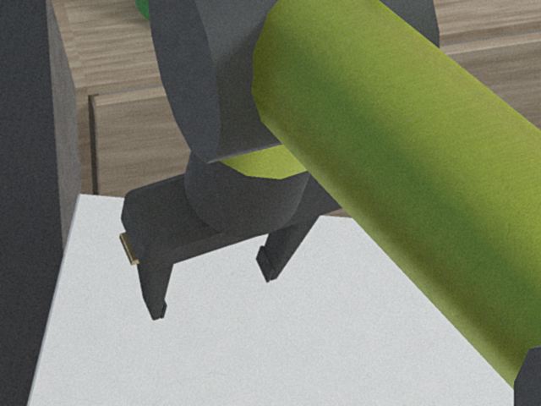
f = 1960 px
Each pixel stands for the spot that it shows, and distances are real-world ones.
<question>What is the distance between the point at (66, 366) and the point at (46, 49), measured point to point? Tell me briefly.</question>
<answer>That's roughly 1705 mm.</answer>
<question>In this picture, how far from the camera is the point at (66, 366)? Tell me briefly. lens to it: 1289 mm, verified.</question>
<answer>It's 1289 mm.</answer>
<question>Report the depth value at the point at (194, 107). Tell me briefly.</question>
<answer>The camera is 807 mm from the point at (194, 107).</answer>
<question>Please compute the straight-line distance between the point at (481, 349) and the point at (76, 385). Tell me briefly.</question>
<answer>694 mm</answer>
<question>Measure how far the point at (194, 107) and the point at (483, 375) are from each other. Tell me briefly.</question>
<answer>538 mm</answer>
